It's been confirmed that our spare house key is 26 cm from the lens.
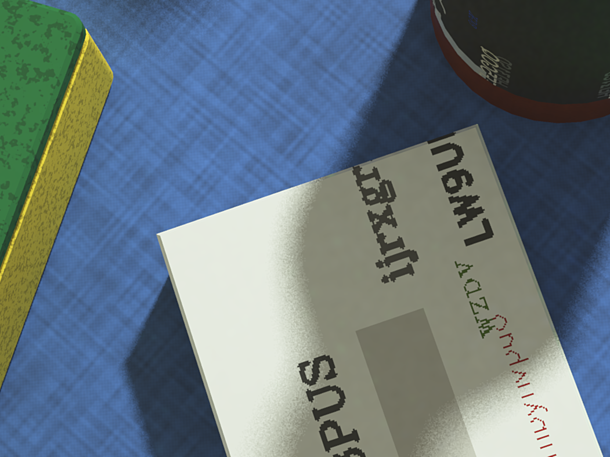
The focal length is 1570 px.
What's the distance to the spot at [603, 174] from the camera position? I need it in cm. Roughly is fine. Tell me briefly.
35 cm.
